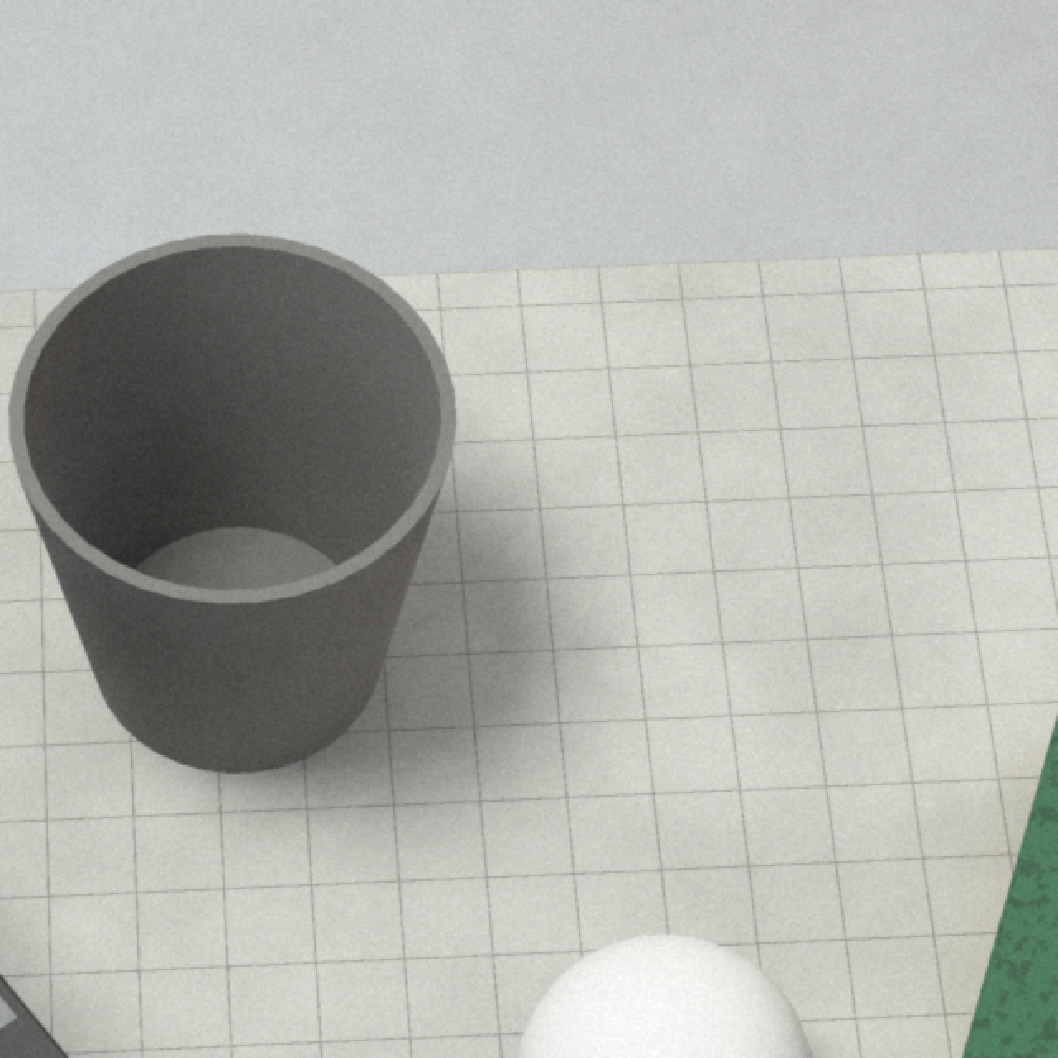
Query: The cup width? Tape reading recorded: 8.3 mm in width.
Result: That 8.3 mm doesn't fit this picture. I'd estimate 8.3 cm.
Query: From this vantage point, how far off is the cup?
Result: 97.9 cm
